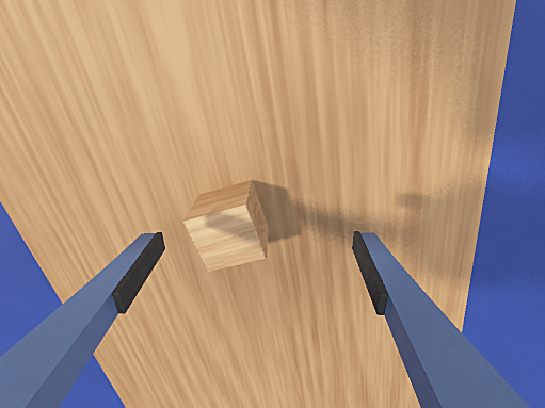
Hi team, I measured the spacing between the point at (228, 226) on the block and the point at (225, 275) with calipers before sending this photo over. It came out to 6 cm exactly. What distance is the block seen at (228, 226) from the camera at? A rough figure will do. Depth: 12 cm.
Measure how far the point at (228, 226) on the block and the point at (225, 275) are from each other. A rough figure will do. I get 6 cm.
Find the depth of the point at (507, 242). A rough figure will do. 16 cm from the camera.
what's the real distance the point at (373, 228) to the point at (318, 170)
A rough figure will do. I get 5 cm.
